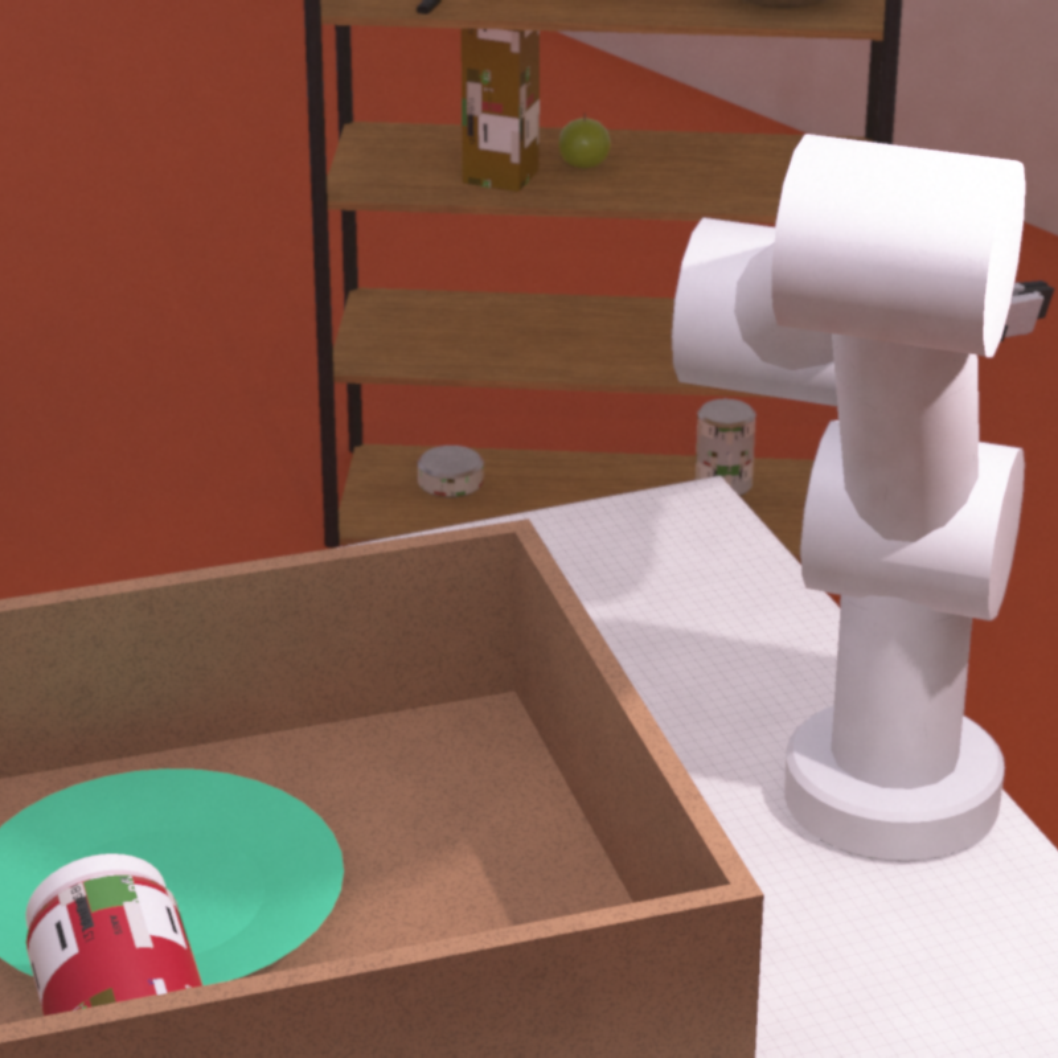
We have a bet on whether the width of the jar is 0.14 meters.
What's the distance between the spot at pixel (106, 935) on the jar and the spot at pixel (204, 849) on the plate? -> Around 0.21 meters, point to point.
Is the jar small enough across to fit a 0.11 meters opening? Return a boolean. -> true
